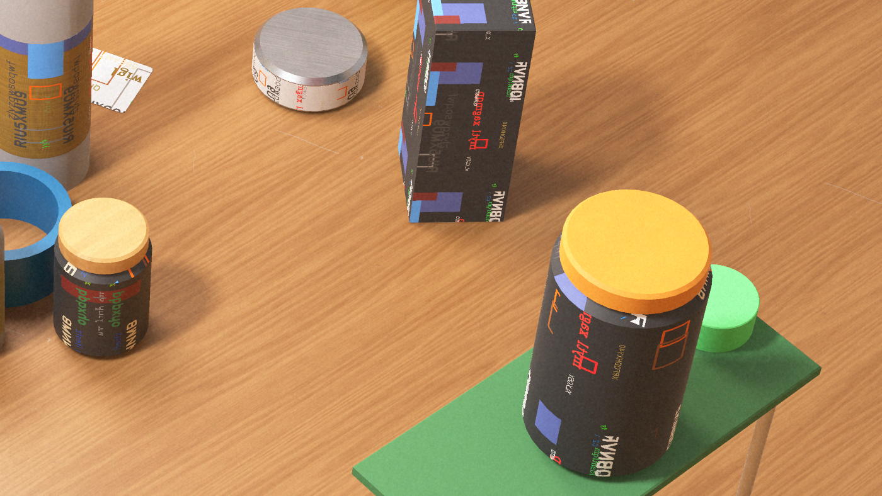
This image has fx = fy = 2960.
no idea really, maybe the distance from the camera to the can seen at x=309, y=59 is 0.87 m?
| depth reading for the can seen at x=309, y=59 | 2.19 m |
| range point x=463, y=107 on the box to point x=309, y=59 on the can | 0.18 m |
